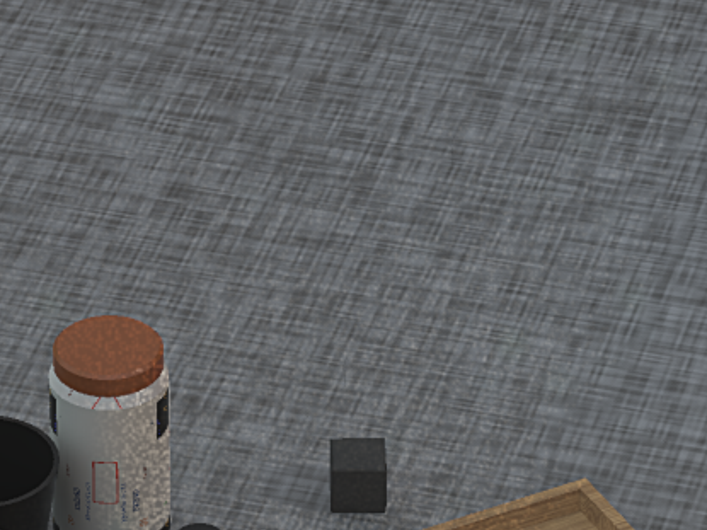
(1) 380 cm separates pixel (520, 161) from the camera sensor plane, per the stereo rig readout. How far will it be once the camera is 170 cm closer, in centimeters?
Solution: 210 cm
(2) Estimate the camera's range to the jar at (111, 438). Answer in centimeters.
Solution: approximately 341 cm
